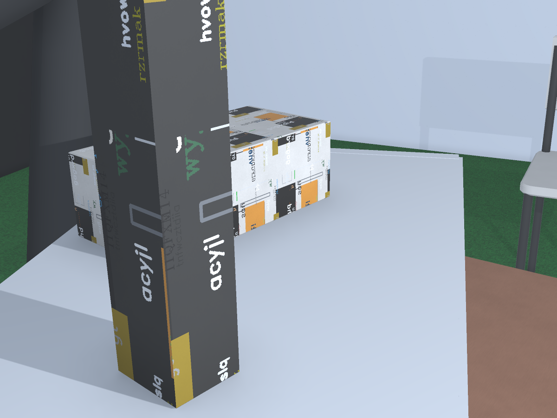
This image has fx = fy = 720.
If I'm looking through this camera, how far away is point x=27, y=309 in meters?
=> 0.409
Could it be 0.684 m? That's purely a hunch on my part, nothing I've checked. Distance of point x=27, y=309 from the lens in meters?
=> 0.409
